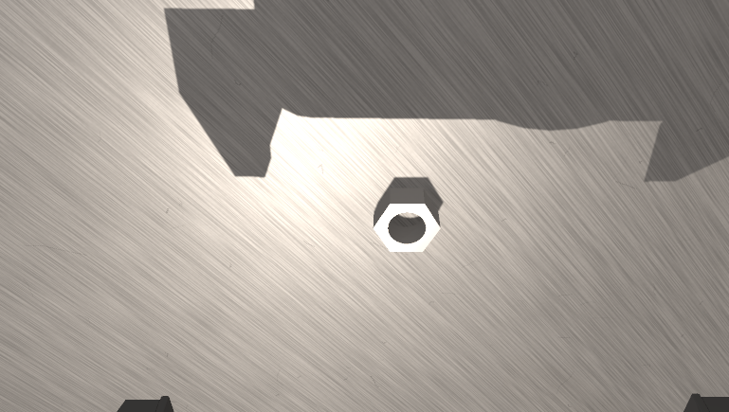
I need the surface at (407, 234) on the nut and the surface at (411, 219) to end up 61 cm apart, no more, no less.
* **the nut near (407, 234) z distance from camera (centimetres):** 16.8
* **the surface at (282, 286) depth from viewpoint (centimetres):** 18.5
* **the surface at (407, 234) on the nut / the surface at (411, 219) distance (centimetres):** 0.5
